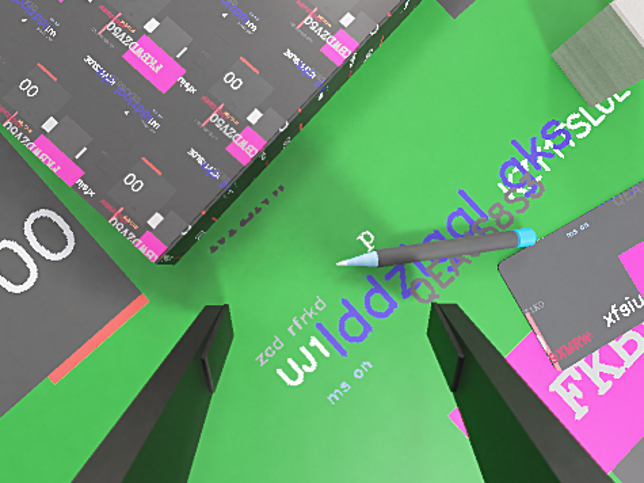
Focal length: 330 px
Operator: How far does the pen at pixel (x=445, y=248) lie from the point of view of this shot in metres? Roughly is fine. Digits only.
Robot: 0.14
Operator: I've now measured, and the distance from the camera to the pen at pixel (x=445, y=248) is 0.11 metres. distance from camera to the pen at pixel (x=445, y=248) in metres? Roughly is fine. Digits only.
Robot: 0.11
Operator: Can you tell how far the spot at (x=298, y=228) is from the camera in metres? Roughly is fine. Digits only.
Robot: 0.11
